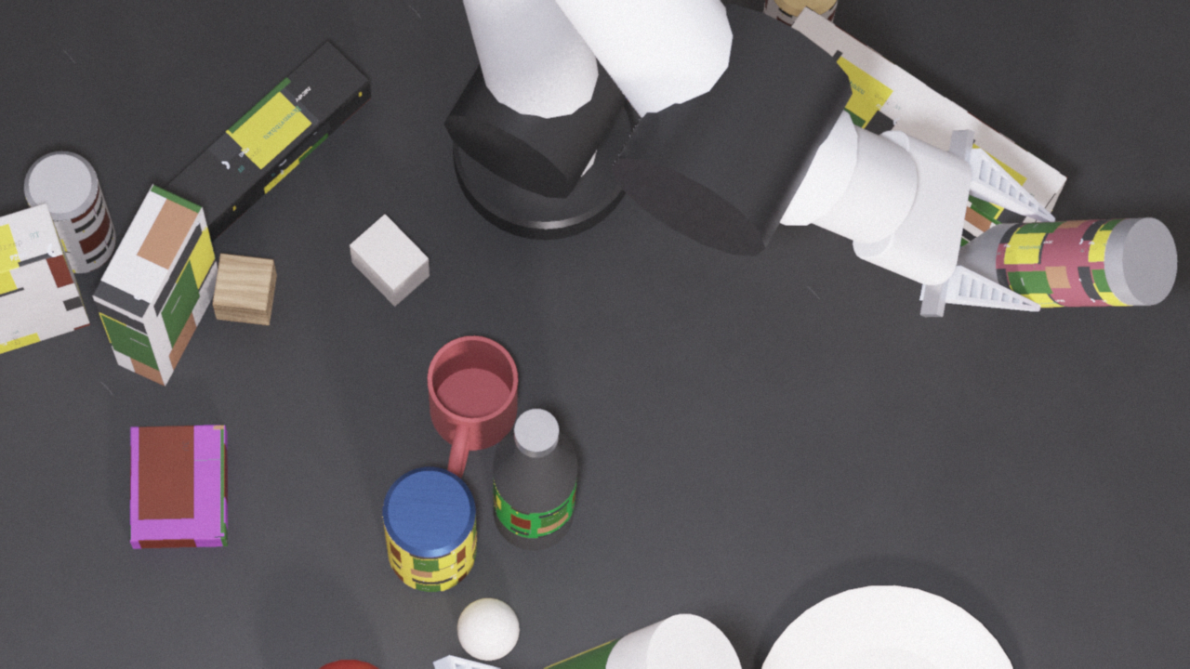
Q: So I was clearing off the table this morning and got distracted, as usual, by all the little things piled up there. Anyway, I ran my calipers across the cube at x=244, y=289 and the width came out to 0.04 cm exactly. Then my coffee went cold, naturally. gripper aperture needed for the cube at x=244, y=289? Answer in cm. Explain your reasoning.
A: 0.04 cm can't be right, so I'll go by the picture.
Distance ≈ 259.9 cm
Opposite edges: (216, 285), (274, 292)
Apparent size = sqrt((274 - 216)^2 + (292 - 285)^2) = 58 px
Focal length ≈ 3480 px
True size = distance * apparent size / focal length = 259.9 * 58 / 3480 = 4.3 cm
